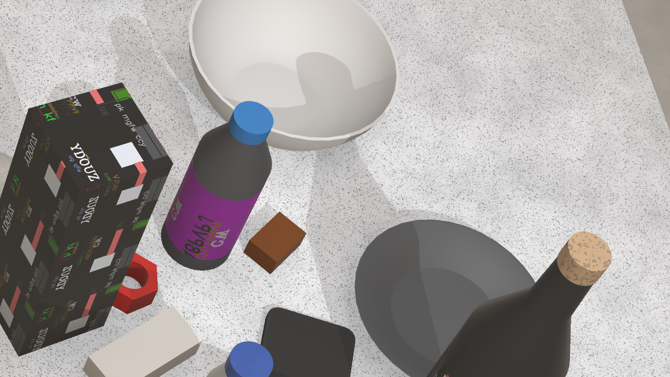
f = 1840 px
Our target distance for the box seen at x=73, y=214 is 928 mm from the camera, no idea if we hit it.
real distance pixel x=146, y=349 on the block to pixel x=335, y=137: 242 mm.
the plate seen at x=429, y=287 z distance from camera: 1485 mm.
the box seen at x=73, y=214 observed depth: 1195 mm.
